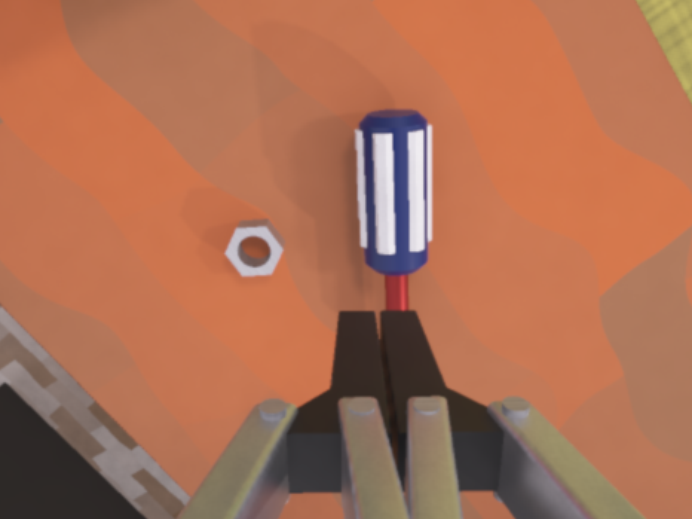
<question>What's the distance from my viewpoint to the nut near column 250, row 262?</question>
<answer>About 25.7 cm</answer>
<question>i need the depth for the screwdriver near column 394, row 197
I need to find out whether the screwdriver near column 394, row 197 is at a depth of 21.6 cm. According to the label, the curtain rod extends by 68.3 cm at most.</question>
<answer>About 22.9 cm</answer>
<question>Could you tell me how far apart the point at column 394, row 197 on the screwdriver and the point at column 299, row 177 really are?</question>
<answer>About 4.2 cm</answer>
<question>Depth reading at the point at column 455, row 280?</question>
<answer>About 26.7 cm</answer>
